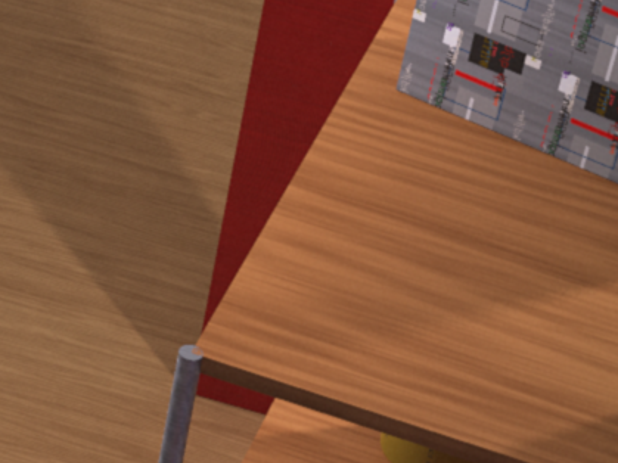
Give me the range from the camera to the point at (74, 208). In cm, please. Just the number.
298.6
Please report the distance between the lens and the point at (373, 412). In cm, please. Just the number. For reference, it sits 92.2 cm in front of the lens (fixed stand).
92.2
